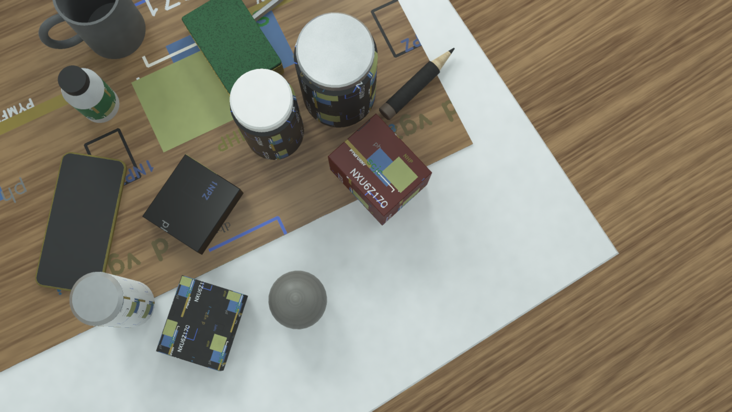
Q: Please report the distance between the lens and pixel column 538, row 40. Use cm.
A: Pixel column 538, row 40 has a depth from the camera of 184 centimetres.
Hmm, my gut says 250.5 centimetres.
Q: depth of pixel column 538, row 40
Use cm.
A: The z-distance from the camera to pixel column 538, row 40 is 184 centimetres.
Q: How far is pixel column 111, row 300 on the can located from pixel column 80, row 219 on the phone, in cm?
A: Going straight from pixel column 111, row 300 on the can to pixel column 80, row 219 on the phone covers 17.7 centimetres.
